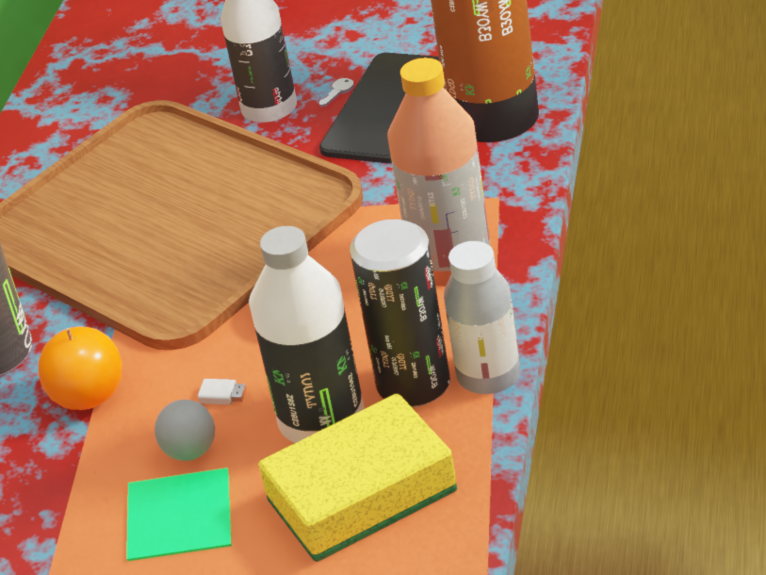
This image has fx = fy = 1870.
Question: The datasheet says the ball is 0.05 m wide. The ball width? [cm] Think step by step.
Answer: Physical size = 5.0 cm (your figure)
There's nothing to calculate: the width is 5.0 cm.
